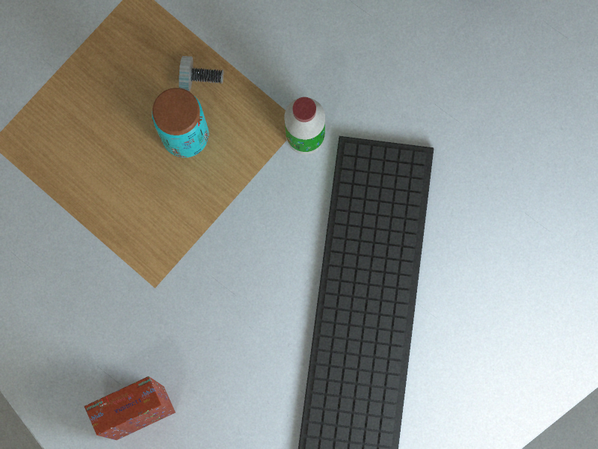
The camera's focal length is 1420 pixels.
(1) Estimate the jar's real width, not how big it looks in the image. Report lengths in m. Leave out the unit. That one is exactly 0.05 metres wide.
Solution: 0.05
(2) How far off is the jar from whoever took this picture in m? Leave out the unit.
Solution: 1.44
